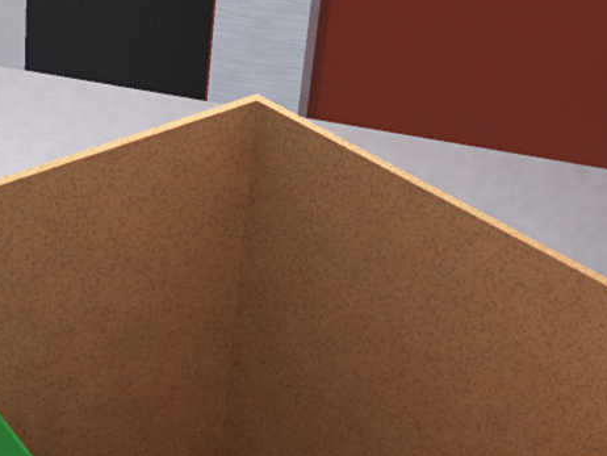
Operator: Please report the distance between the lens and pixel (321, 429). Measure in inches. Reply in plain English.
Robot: Measured from the camera, pixel (321, 429) is 28.6in away.
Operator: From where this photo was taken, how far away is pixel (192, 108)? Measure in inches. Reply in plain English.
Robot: In camera coordinates, pixel (192, 108) has a depth of 46.5in.
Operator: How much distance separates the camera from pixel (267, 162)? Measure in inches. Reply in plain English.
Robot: The distance from the camera to pixel (267, 162) is 27.4in.
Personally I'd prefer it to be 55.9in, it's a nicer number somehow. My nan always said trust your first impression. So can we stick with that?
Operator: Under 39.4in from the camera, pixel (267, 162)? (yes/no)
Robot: yes
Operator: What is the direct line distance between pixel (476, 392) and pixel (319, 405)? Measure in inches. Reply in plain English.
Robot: The 3D distance between pixel (476, 392) and pixel (319, 405) comes to 3.8in.
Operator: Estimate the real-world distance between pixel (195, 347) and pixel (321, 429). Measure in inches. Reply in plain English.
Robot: A straight line from pixel (195, 347) to pixel (321, 429) would be 2.7in long.
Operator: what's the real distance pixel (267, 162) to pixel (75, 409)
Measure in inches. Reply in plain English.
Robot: A string stretched from pixel (267, 162) to pixel (75, 409) would measure 5.4in.
